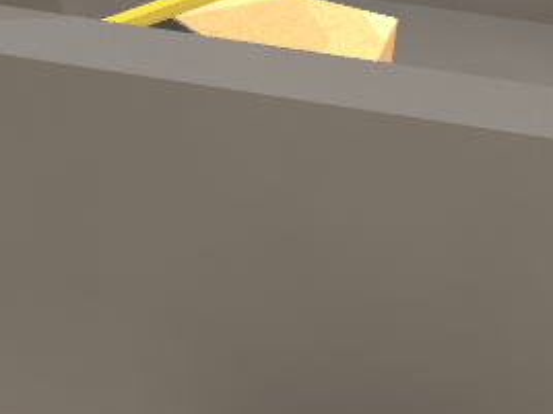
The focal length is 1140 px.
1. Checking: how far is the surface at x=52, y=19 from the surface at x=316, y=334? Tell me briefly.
roughly 64 millimetres
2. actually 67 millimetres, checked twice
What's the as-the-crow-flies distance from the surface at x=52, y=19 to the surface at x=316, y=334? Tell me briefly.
67 millimetres
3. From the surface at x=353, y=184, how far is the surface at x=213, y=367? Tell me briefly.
I get 55 millimetres.
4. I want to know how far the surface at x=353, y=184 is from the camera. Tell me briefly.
The depth is 162 millimetres.
